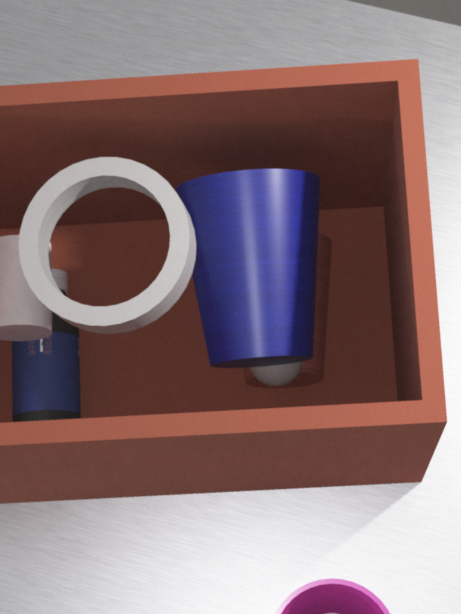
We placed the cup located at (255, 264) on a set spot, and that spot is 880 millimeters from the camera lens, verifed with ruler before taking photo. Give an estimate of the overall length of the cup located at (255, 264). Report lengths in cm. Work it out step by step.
Distance = 88.0 cm (your figure)
Opposite edges: (246, 169), (261, 365)
Span in the image = √((261 - 246)² + (365 - 169)²) = 197 px
Focal length ≈ 1530 px
Actual span = distance × span in the image / focal length = 88.0 × 197 / 1530 = 11.3 cm
